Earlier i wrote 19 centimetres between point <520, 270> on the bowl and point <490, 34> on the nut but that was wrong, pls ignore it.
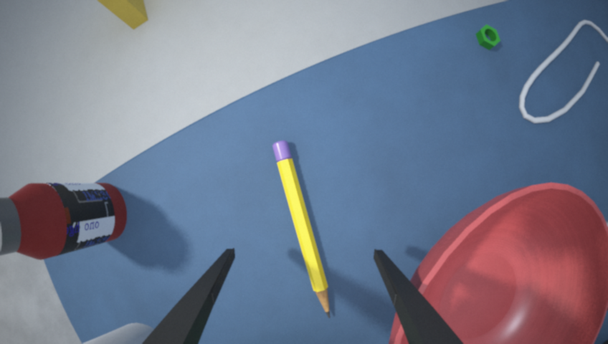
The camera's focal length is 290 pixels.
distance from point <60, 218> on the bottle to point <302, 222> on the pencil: 14.3 centimetres
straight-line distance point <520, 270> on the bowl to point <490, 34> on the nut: 17.9 centimetres
